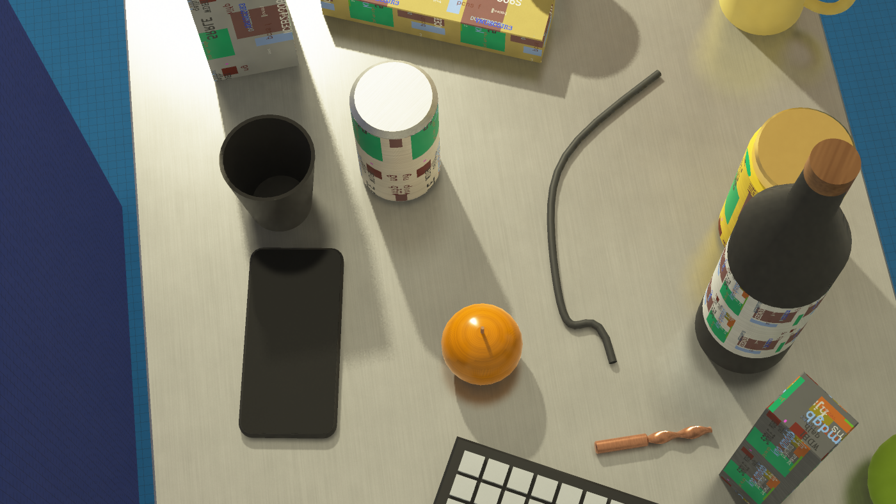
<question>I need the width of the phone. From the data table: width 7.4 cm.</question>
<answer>7.4 cm</answer>
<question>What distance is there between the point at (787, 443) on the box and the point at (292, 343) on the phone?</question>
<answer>roughly 39.2 cm</answer>
